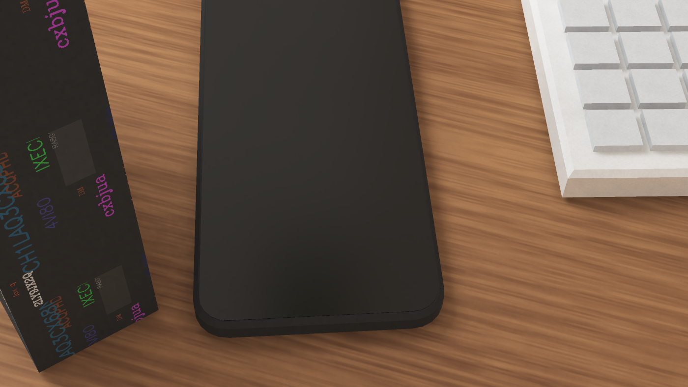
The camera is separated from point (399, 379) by 29.2 centimetres.
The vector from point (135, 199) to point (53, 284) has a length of 6.9 centimetres.
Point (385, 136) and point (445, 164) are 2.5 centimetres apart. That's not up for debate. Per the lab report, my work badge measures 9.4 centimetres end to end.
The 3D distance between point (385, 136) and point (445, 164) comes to 2.5 centimetres.
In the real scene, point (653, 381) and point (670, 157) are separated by 8.3 centimetres, point to point.
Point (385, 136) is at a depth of 36.7 centimetres.
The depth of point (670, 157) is 35.5 centimetres.
